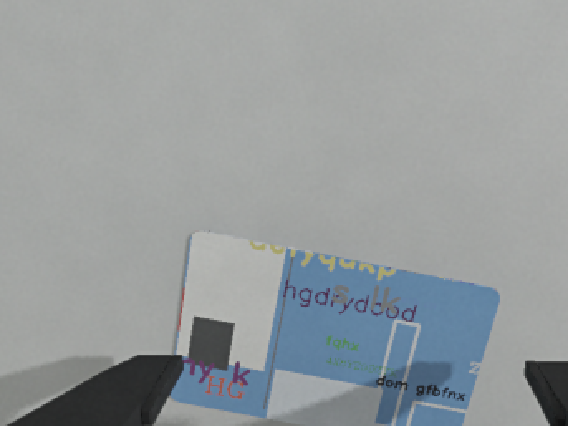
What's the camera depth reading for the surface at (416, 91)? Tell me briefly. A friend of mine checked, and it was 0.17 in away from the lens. That 0.17 in doesn't fit this picture. I'd estimate 4.8 in.
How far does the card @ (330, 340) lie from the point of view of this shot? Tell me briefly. It's about 5.7 in away.
